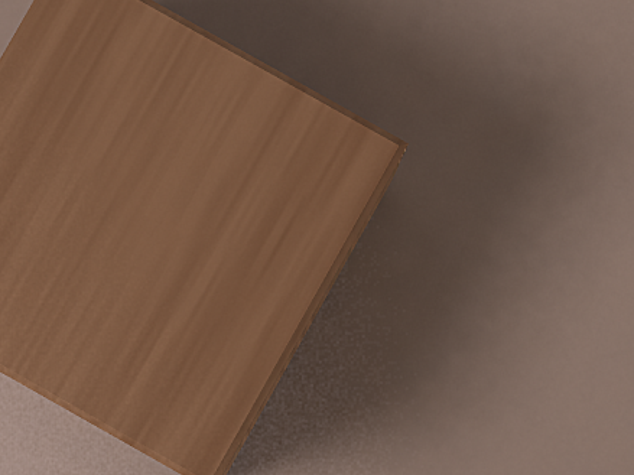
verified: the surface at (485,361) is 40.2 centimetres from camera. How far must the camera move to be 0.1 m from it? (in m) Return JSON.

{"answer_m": 0.302}

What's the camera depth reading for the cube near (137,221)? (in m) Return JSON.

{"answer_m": 0.353}

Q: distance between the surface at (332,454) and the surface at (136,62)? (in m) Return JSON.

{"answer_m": 0.075}

